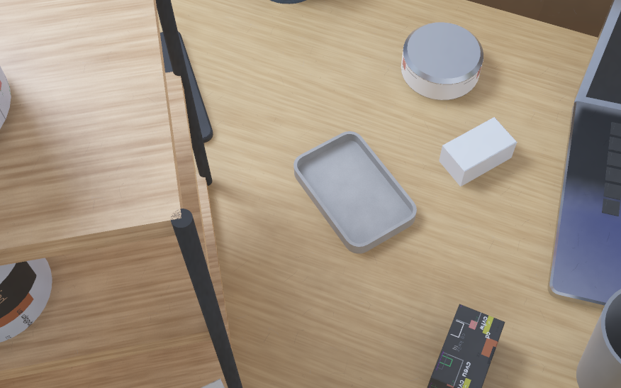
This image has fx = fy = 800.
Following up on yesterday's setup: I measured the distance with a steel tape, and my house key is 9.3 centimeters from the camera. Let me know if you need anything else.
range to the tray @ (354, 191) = 79.1 centimeters
